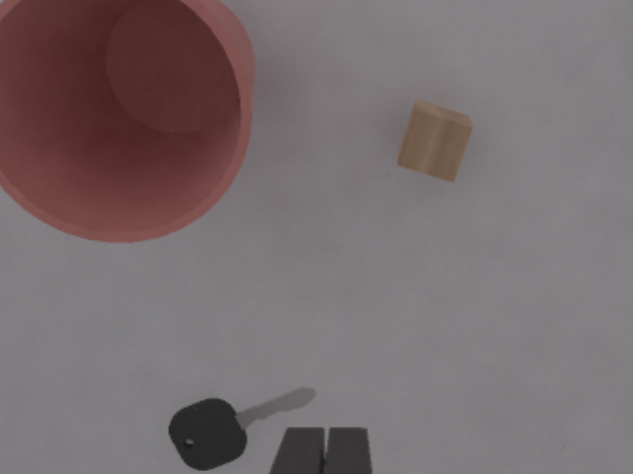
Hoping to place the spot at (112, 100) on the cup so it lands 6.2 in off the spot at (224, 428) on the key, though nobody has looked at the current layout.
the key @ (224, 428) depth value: 15.4 in.
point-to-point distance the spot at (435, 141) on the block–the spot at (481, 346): 3.6 in.
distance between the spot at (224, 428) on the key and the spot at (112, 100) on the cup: 5.4 in.
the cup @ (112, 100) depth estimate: 13.7 in.
